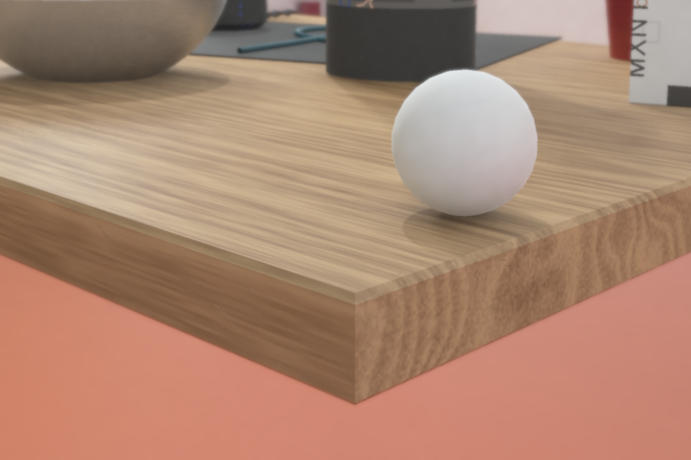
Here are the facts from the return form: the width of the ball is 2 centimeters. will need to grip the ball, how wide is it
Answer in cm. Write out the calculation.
Actual span ≈ 2.0 cm (given)
Answer: 2.0 cm
